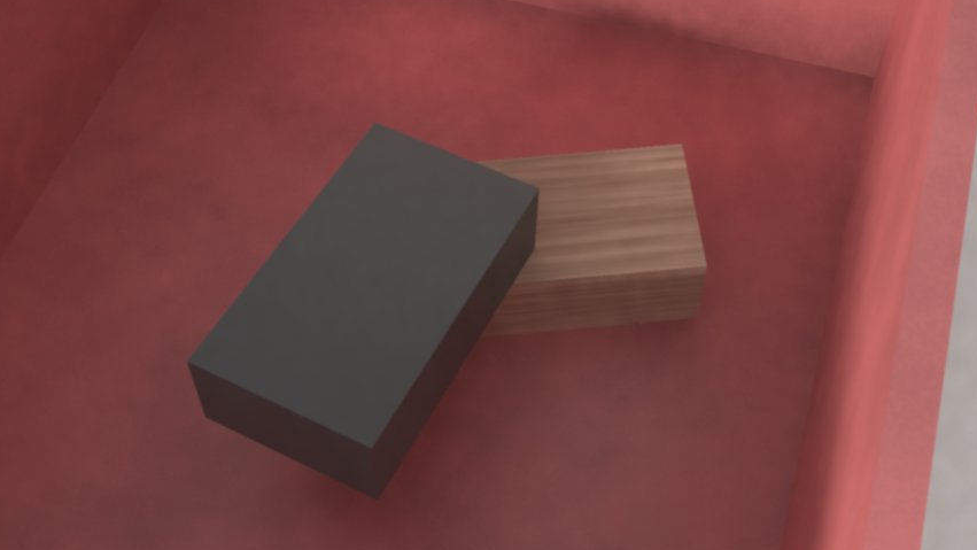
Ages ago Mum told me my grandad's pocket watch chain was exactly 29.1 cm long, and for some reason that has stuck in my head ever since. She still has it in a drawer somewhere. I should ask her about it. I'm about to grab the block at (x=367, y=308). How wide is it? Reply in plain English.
The span of the block at (x=367, y=308) from edge to edge is 6.3 cm.

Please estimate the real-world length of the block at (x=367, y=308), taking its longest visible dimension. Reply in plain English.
The true length of the block at (x=367, y=308), not its pixel size, is 10.3 cm.

